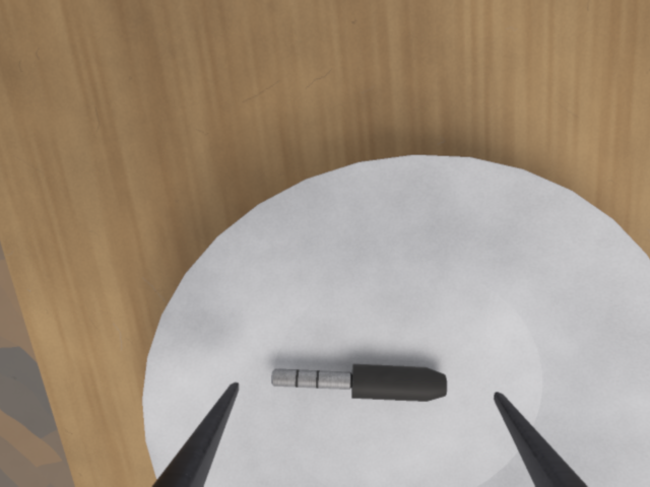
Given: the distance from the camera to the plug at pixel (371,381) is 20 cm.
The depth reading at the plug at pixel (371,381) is 20 cm.
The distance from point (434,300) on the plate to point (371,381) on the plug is 4.9 cm.
